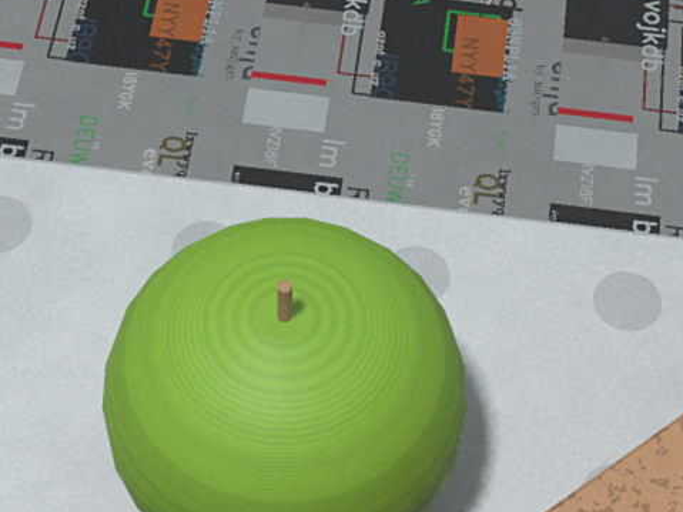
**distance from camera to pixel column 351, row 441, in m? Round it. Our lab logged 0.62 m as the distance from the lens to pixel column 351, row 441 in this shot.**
0.62 m

